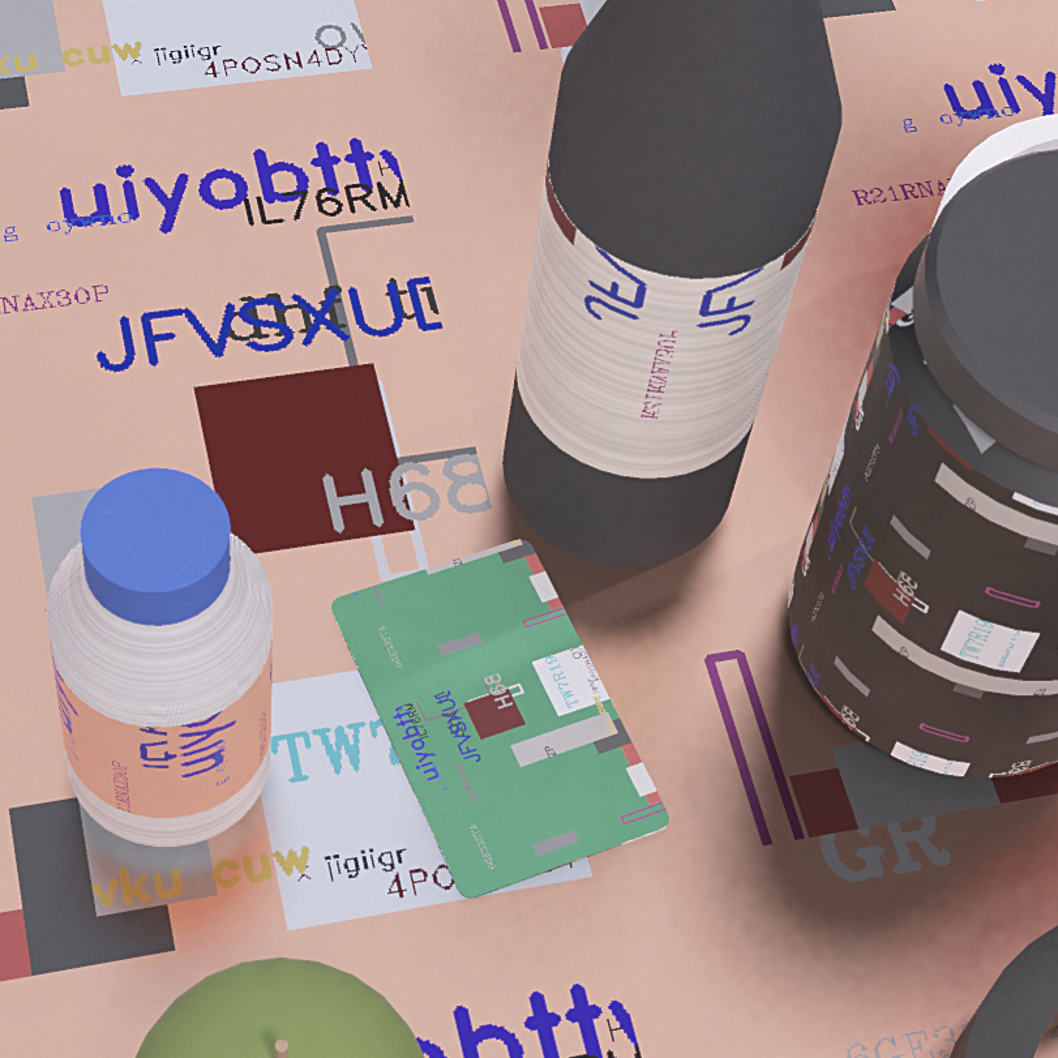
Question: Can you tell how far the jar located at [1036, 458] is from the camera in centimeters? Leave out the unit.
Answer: 48.2

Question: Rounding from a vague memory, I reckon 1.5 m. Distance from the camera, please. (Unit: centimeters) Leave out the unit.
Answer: 48.2

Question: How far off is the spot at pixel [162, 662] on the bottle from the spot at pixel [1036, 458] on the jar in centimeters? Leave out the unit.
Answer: 18.1

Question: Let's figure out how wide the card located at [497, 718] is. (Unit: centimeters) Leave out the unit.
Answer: 5.3

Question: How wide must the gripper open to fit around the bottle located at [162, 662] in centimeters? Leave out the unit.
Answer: 4.6

